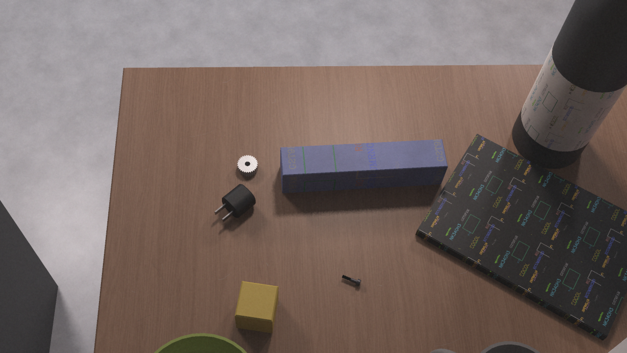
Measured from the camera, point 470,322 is 80.2 cm away.
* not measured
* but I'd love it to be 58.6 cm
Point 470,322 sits 80.2 cm from the camera.
